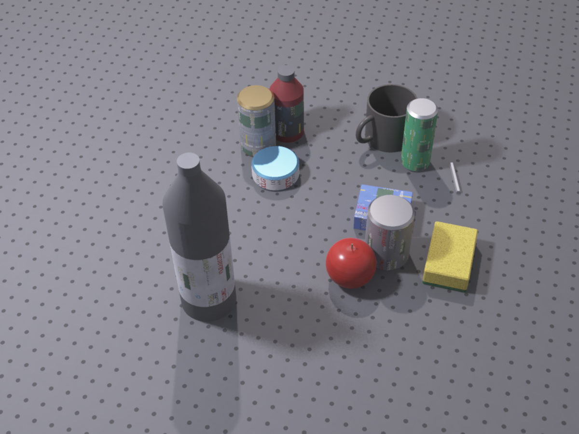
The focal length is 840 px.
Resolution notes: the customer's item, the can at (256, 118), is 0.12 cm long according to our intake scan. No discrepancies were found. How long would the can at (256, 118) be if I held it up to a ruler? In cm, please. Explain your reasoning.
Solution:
0.12 cm can't be right, so I'll go by the picture.
Distance ≈ 151.3 cm
Edges: (255, 85), (257, 151)
Size in pixels = √((257 − 255)² + (151 − 85)²) = 66 px
Physical size = distance × size in pixels ÷ focal length = 151.3 × 66 ÷ 840 = 11.9 cm
